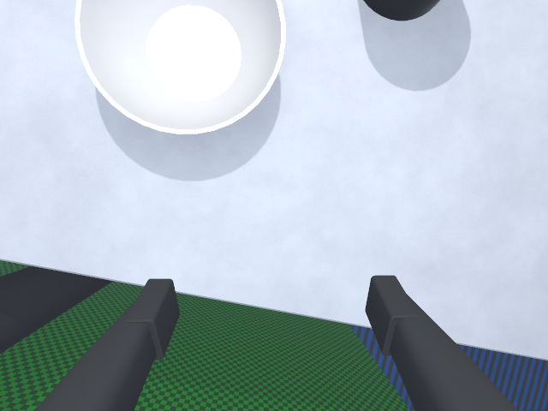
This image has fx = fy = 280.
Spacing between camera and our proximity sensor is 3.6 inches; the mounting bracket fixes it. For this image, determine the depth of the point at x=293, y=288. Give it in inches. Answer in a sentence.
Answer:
The point at x=293, y=288 sits about 8.9 inches away.
